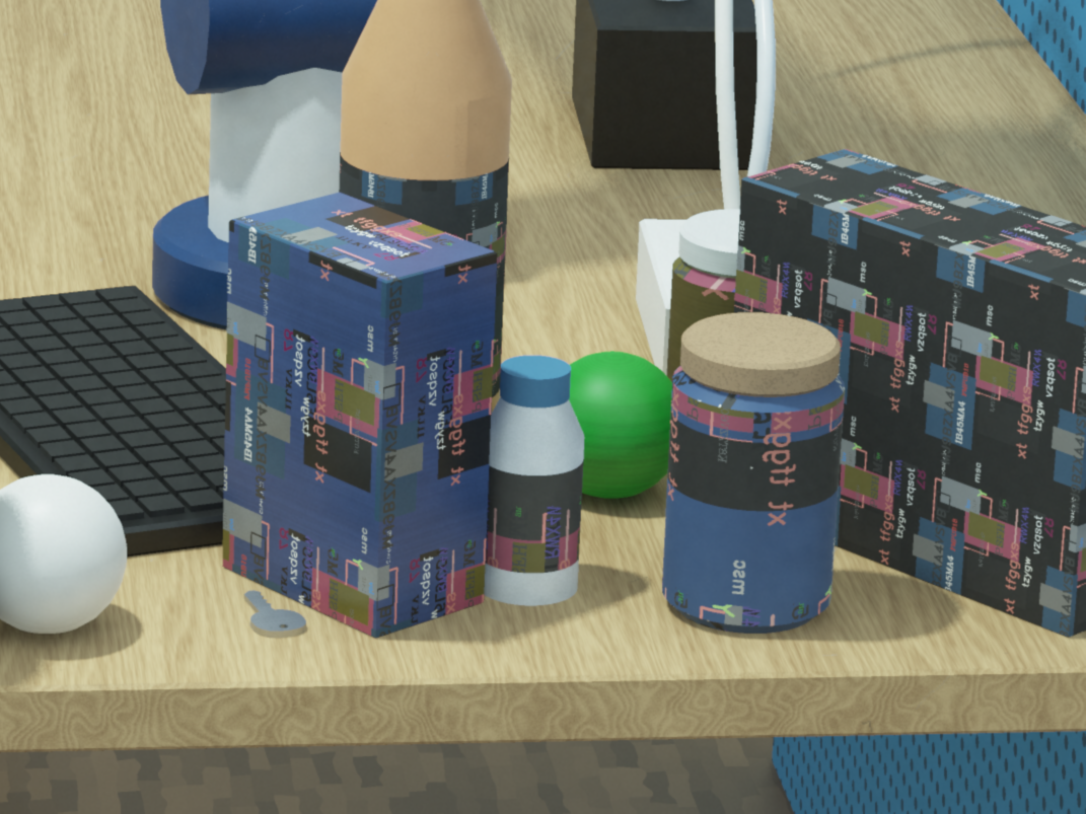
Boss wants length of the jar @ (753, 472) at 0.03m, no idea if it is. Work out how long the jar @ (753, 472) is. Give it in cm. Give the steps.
Distance from the camera ≈ 216.1 cm
Endpoints: (745, 633), (762, 313)
Size in the image = √((762 - 745)² + (633 - 313)²) = 320 px
Focal length ≈ 5080 px
True size = distance from the camera × size in the image / focal length = 216.1 × 320 / 5080 = 13.6 cm
